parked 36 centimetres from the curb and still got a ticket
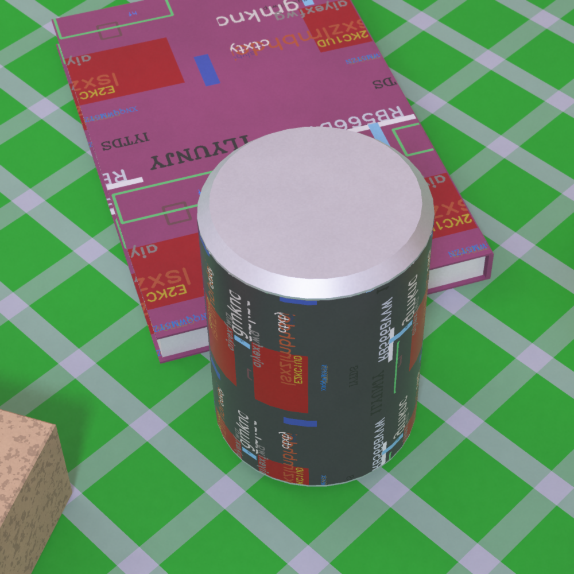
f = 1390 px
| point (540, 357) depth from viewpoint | 52.9 centimetres. |
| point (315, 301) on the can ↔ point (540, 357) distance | 14.8 centimetres. |
